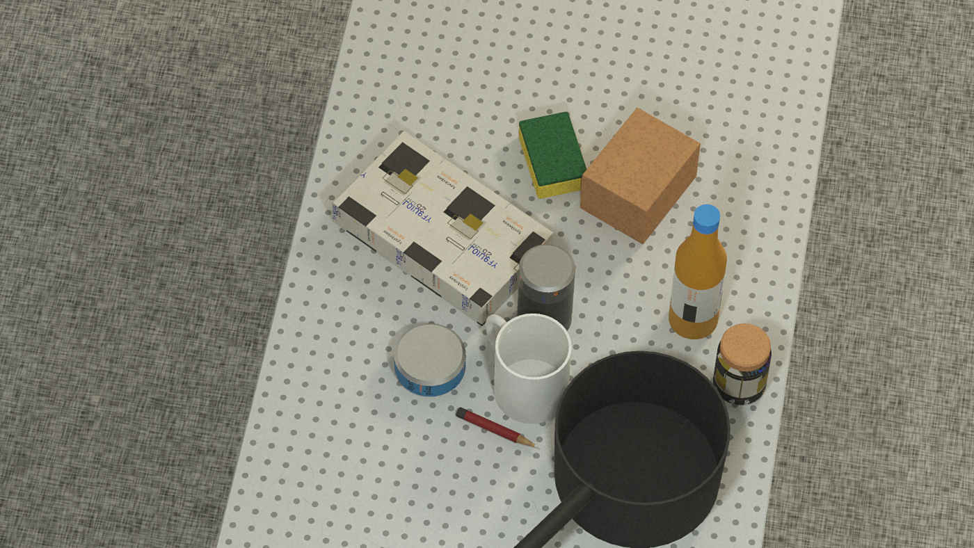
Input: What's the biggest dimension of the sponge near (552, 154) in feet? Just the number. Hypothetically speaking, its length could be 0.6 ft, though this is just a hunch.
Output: 0.3
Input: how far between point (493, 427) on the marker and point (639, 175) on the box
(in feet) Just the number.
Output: 1.2
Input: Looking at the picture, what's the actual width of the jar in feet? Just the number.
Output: 0.2
